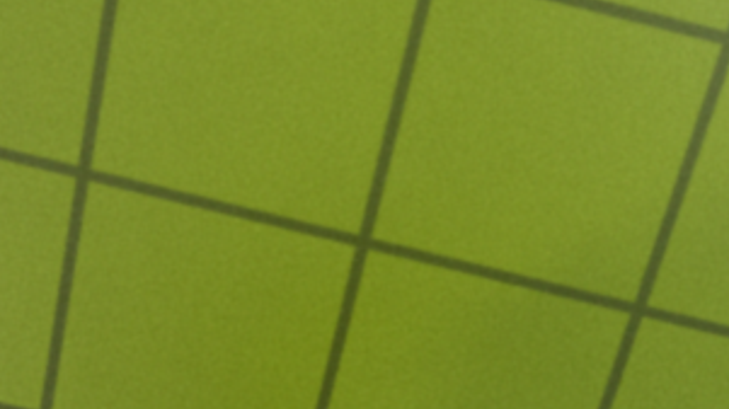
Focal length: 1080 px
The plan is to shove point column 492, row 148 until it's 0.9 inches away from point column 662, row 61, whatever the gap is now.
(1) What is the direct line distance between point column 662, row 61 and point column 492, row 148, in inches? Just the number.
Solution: 0.7
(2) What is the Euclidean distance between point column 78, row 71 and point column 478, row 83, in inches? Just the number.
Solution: 1.6
